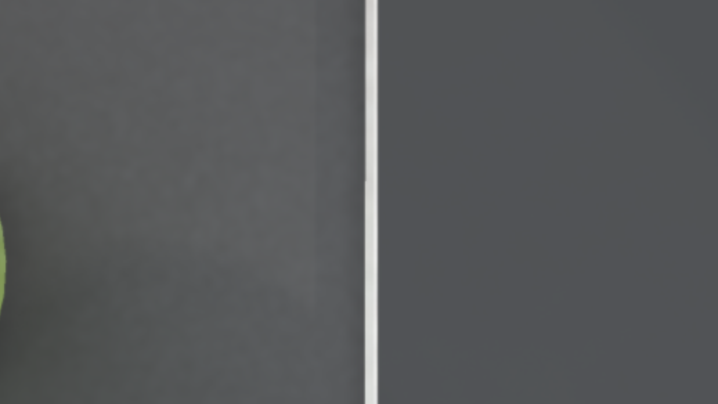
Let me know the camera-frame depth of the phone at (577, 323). That's 0.42 m.
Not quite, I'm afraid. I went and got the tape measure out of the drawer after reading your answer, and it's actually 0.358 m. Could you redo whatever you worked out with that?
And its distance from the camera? 0.358 m, going by the figure you gave.
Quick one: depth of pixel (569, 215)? The camera is 0.361 m from pixel (569, 215).
